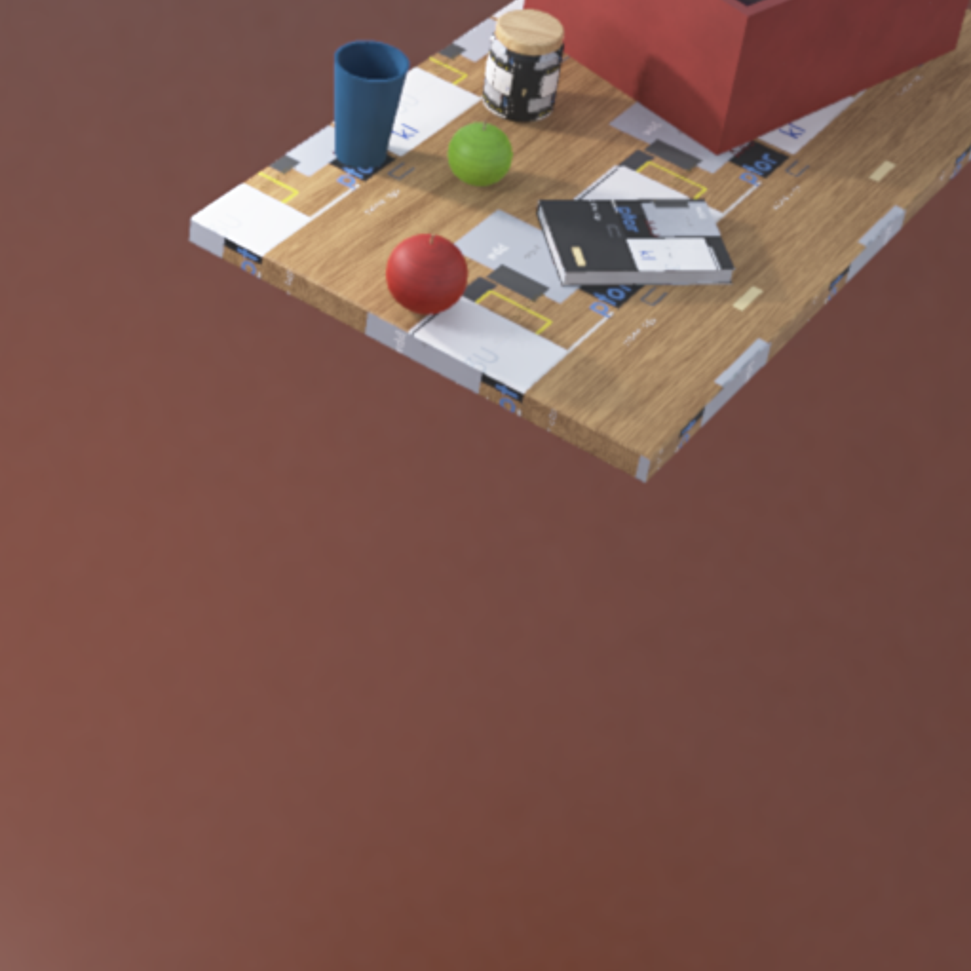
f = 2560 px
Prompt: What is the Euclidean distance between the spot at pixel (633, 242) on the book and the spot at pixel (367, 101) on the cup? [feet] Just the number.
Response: 1

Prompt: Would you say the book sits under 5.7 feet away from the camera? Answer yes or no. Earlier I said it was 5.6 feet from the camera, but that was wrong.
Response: No.

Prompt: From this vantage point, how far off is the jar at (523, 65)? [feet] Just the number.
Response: 8.5

